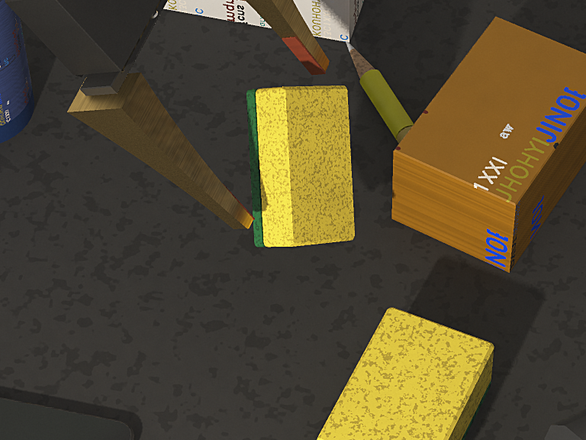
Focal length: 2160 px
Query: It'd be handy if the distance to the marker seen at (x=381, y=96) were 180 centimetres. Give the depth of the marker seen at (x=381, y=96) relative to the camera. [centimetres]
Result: 132.1 centimetres
